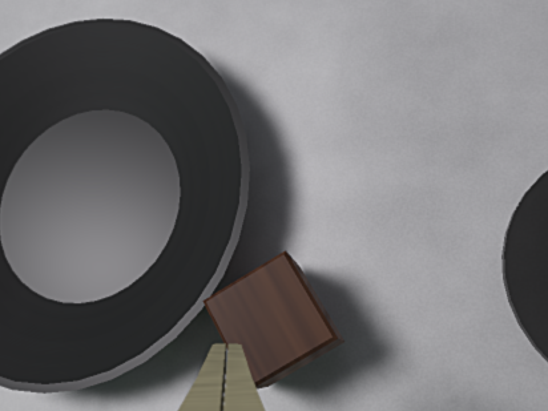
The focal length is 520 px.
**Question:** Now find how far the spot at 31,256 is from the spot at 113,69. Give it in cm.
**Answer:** 8.6 cm

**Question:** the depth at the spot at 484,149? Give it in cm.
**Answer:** 19.3 cm

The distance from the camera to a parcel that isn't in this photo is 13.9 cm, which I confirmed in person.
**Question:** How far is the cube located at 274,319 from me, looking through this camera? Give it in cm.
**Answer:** 15.9 cm

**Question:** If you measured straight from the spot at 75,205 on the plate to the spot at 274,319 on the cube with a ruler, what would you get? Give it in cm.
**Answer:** 10.7 cm

